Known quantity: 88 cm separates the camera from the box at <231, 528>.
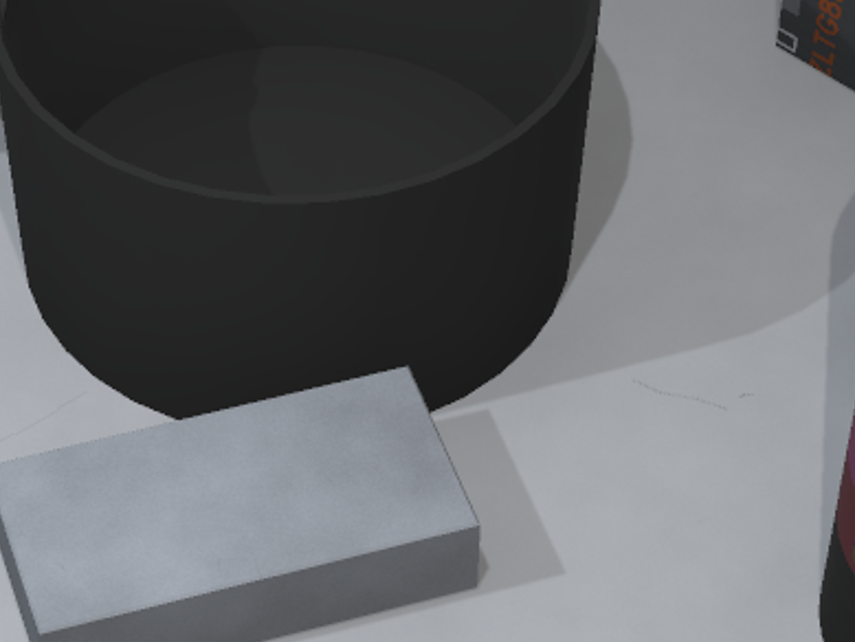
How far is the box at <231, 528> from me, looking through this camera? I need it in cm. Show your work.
Depth = 88.0 cm (your figure)
Answer: 88.0 cm
